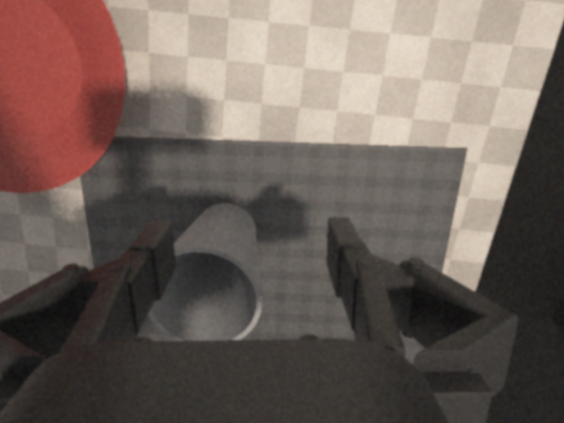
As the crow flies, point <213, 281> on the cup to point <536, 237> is 1.446m.
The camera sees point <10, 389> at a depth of 0.08m.
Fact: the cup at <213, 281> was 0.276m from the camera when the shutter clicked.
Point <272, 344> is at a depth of 0.067m.
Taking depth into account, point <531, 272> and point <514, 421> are 0.759m apart.
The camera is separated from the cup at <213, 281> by 0.276m.
